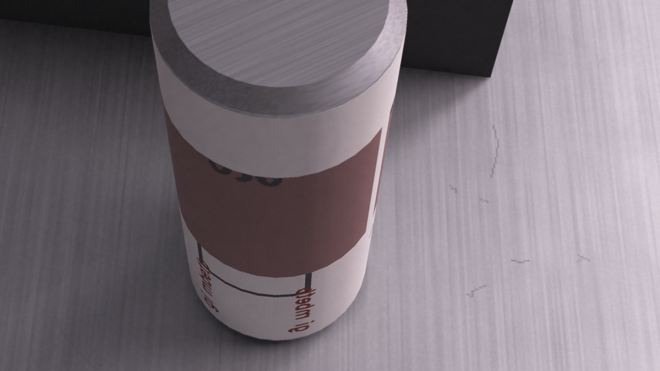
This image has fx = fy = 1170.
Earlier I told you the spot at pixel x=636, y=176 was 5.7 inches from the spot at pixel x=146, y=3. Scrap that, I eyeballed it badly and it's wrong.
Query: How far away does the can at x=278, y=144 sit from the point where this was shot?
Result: about 9.4 inches
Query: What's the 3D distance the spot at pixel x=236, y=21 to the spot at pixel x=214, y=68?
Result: about 0.5 inches
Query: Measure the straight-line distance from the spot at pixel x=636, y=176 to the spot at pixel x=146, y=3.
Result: about 6.6 inches
